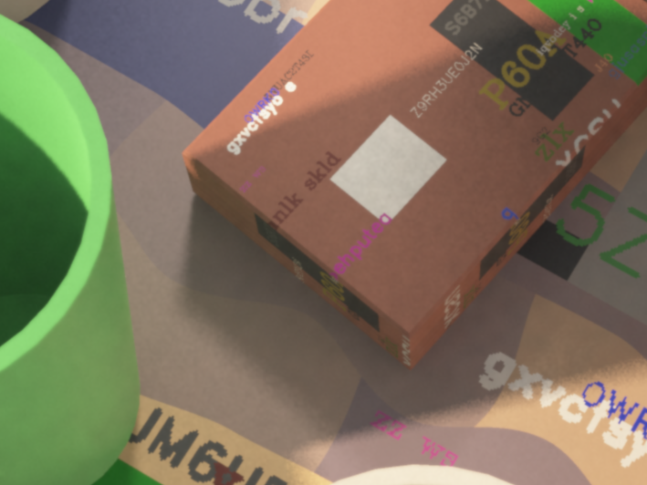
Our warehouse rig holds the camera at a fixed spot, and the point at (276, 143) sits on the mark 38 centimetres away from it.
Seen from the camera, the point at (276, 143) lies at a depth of 38 centimetres.
